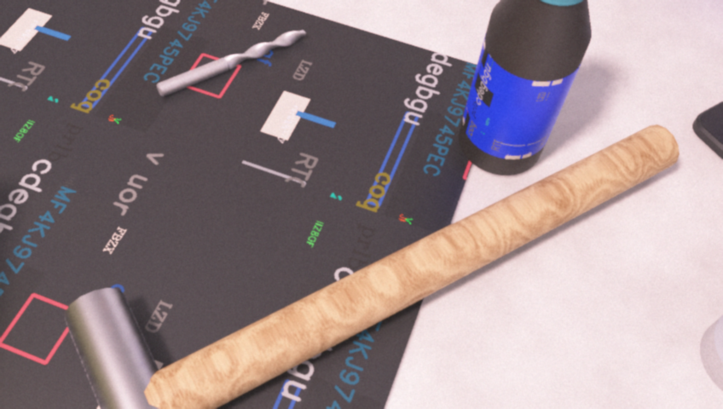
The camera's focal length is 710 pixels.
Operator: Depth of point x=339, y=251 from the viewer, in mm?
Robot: Approx. 356 millimeters.
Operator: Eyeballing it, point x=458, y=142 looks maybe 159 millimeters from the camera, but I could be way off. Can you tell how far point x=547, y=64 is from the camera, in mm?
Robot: Approx. 316 millimeters.
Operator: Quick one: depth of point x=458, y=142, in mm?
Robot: Approx. 398 millimeters.
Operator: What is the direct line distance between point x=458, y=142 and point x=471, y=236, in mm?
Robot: Approx. 80 millimeters.
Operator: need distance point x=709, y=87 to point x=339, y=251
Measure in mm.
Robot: Approx. 256 millimeters.
